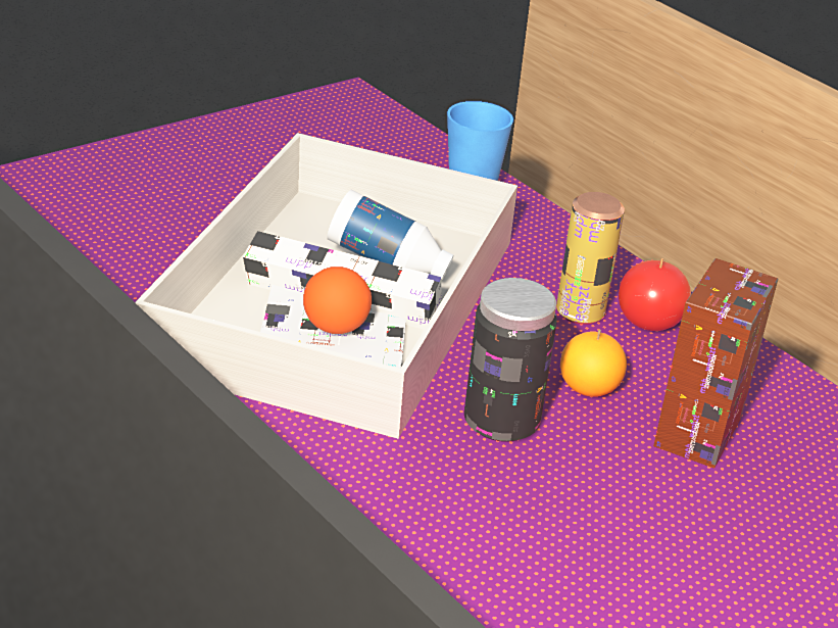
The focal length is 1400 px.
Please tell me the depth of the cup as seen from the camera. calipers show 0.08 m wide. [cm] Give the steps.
Actual span = 8.0 cm (given)
Endpoints: (448, 131), (506, 145)
Span in pixels = sqrt((506 - 448)**2 + (145 - 131)**2) = 60 px
Depth = focal length * actual span / span in pixels = 1400 * 8.0 / 60 = 186.7 cm
